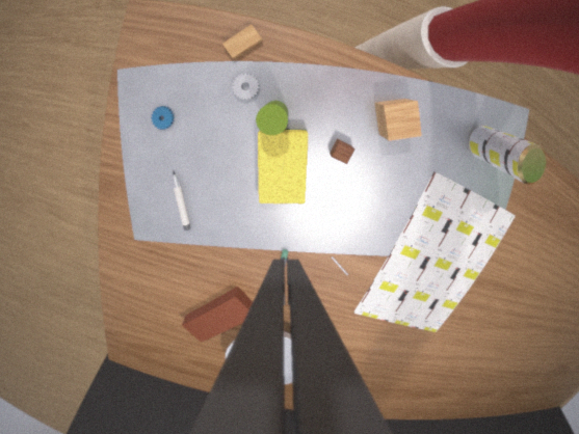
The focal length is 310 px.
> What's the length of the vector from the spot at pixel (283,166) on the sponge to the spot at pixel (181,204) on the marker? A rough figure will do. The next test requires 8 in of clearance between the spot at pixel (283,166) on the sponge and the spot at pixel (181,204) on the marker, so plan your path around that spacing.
7 in
